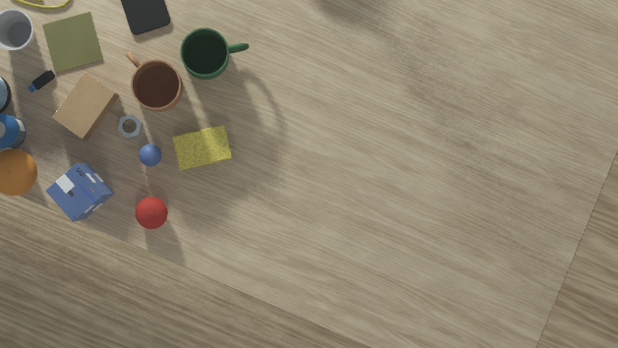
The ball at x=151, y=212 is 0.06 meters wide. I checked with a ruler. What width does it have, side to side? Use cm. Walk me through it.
Real span ≈ 6.0 cm (from the question)
There's nothing to calculate: the width is 6.0 cm.
